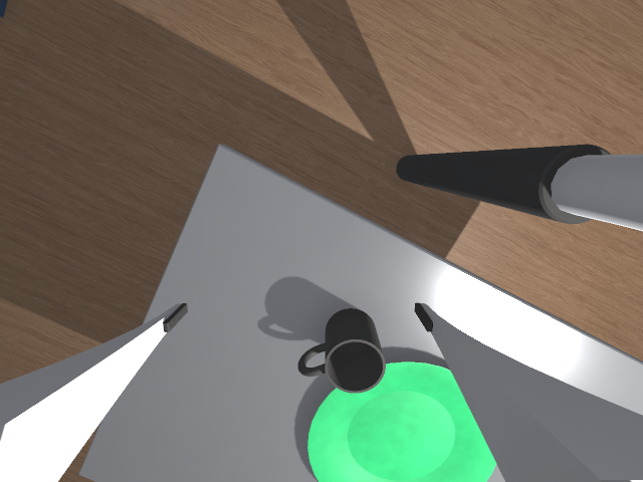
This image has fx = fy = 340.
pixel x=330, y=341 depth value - 39 centimeters.
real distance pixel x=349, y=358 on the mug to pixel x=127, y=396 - 32 centimeters.
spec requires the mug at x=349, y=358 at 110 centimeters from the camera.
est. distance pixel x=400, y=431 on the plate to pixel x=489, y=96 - 109 centimeters.
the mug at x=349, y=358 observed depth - 44 centimeters.
